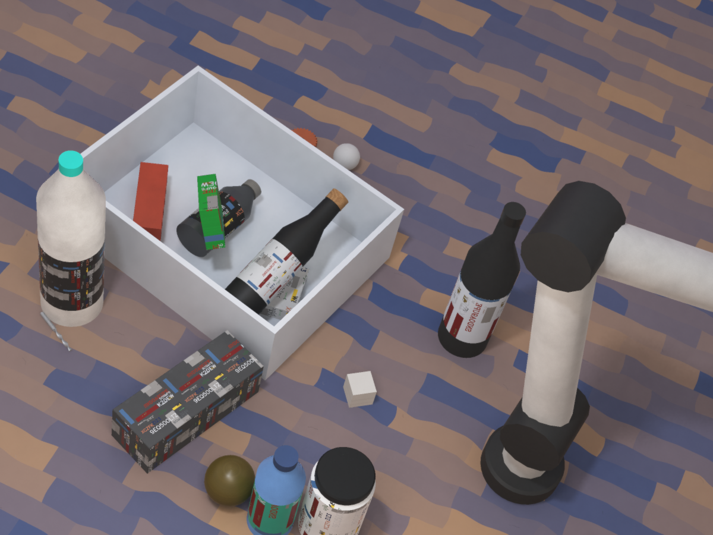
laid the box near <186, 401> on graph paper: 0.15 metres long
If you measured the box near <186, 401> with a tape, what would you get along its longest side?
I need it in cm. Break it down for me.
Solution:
Actual size = 15.0 cm (given)
Answer: 15.0 cm
